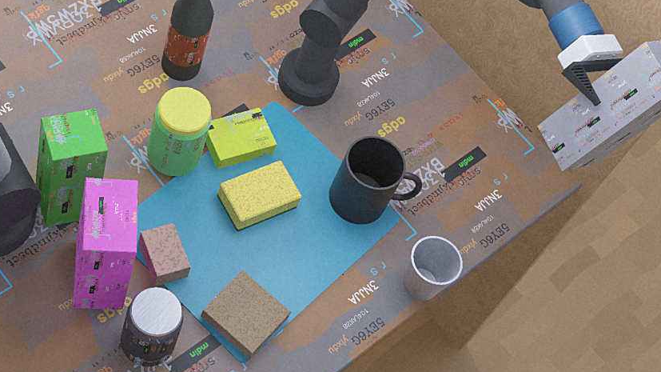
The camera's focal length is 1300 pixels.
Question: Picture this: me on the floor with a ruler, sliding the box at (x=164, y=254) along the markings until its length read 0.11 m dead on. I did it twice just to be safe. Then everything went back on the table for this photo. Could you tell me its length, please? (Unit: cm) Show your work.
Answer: Real size ≈ 11.0 cm, as given
So the length is 11.0 cm.
